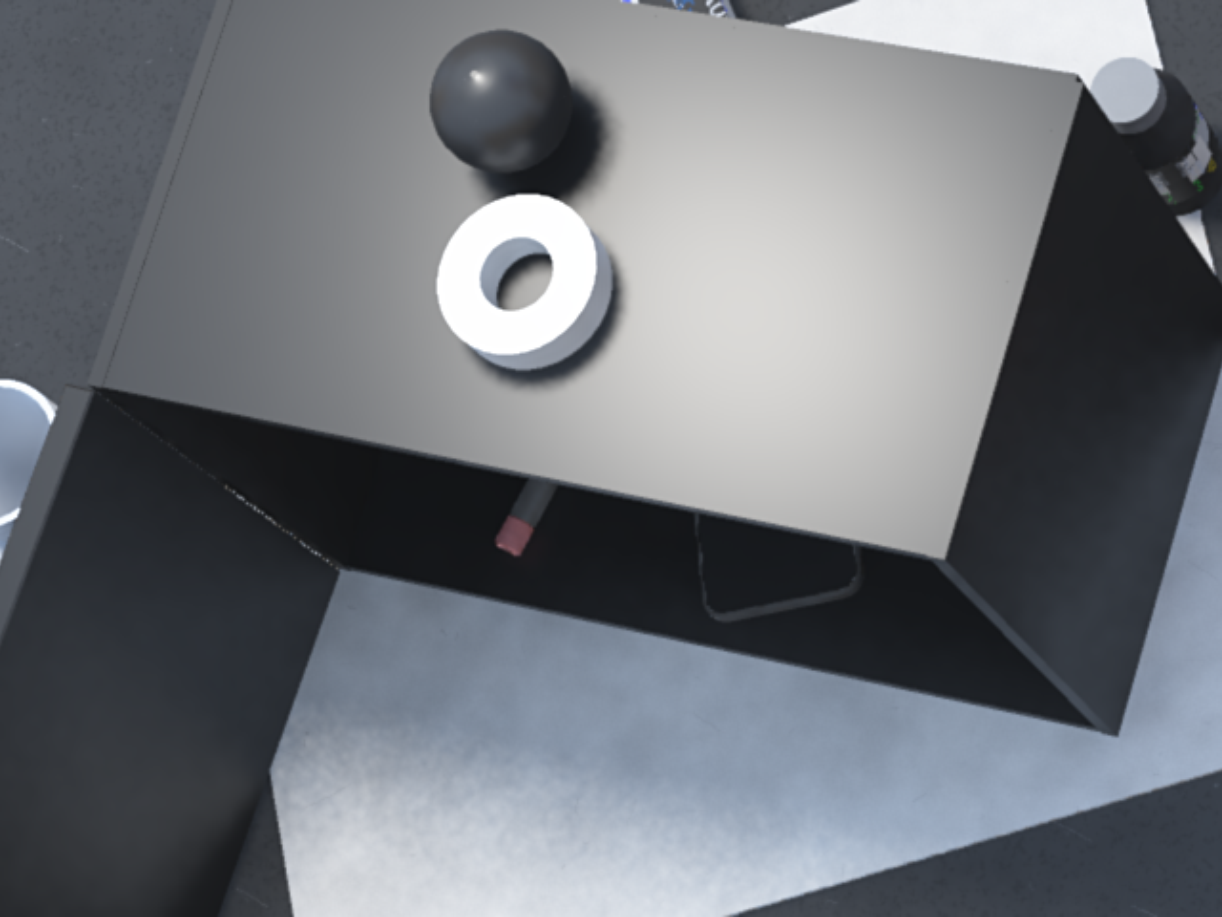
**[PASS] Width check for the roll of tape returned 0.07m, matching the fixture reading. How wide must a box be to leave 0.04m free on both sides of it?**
0.15m.

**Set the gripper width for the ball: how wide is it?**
0.06m.

